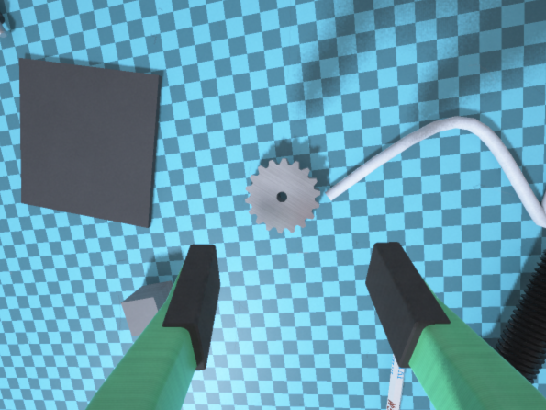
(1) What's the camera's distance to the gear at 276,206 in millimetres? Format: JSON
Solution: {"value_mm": 164}
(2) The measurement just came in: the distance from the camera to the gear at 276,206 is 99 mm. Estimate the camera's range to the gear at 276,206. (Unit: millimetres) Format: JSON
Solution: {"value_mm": 99}
